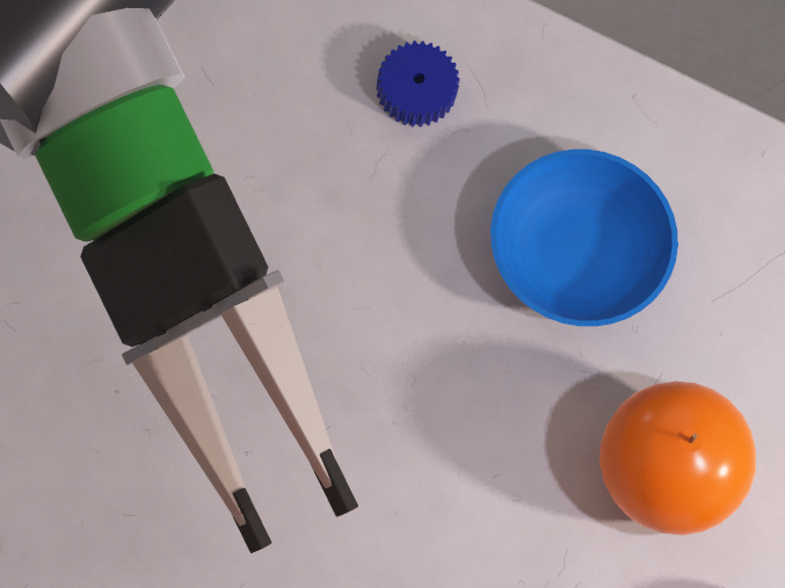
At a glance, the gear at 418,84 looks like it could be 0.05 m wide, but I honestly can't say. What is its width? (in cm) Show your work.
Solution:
Depth ≈ 131.2 cm
Edge pixels: (379, 73), (456, 95)
Span in pixels = sqrt((456 - 379)^2 + (95 - 73)^2) = 80 px
Focal length ≈ 2500 px
Real span = depth * span in pixels / focal length = 131.2 * 80 / 2500 = 4.2 cm
